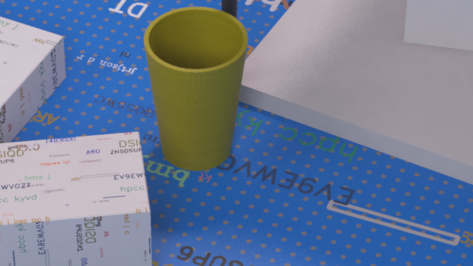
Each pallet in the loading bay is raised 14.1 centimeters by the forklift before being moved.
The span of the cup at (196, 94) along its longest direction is 10.7 centimeters.
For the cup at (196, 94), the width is 5.8 centimeters.
